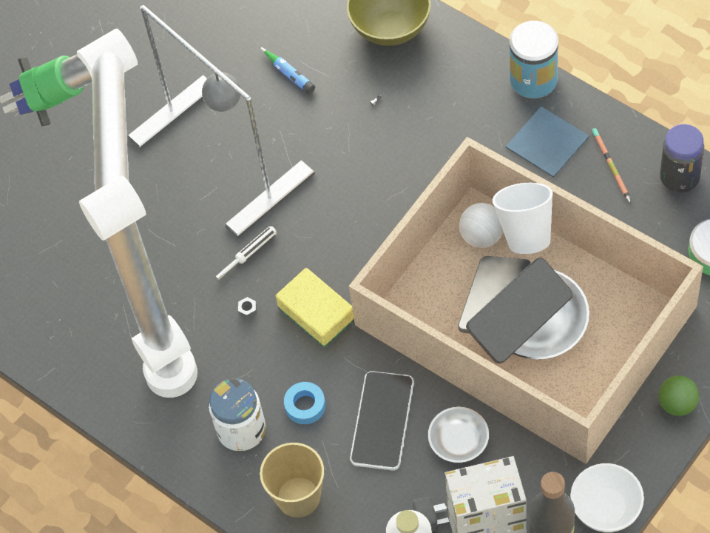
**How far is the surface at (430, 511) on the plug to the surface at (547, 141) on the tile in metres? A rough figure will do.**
0.6 metres

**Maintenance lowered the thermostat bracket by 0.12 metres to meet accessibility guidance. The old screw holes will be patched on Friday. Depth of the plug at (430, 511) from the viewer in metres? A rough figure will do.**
2.7 metres

